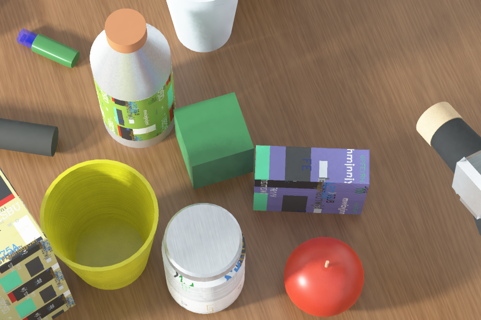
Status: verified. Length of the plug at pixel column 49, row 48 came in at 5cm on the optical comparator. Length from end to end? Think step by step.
Real size ≈ 5.0 cm (as stated)
Answer: 5.0 cm
